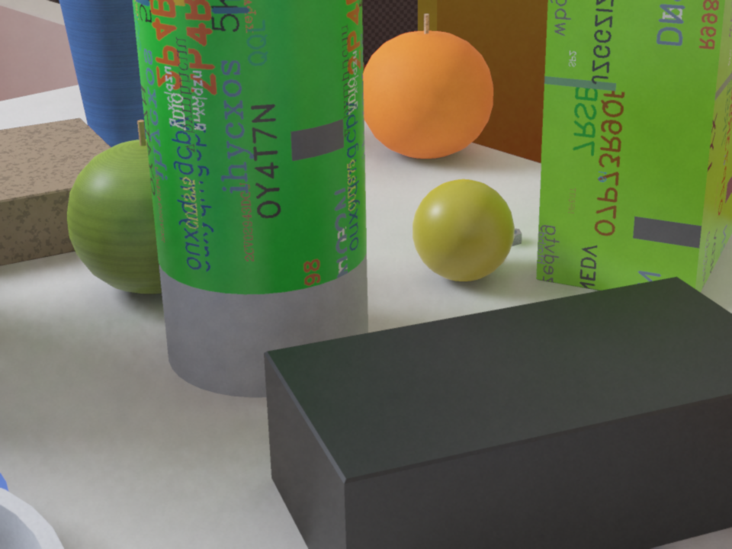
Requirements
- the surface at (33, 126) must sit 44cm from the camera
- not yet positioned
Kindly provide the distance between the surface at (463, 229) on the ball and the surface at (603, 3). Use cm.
10.3cm.
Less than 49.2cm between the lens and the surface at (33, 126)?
No.
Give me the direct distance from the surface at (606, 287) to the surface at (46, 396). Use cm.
22.6cm.
